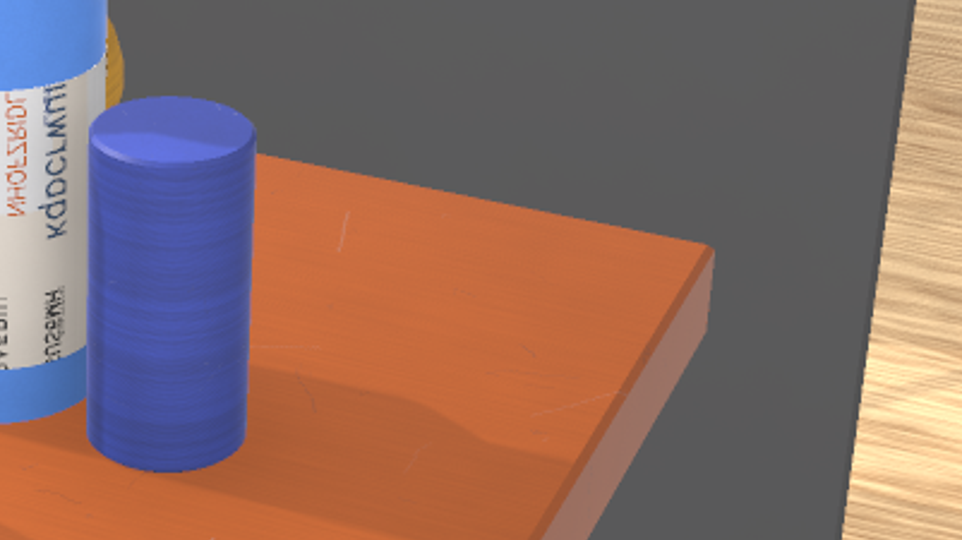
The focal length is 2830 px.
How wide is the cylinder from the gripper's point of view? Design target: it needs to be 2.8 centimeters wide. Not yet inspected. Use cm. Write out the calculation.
Distance ≈ 65.7 cm
Endpoints: (88, 282), (251, 286)
Apparent size = √((251 − 88)² + (286 − 282)²) = 163 px
Physical size = distance × apparent size / focal length = 65.7 × 163 / 2830 = 3.8 cm
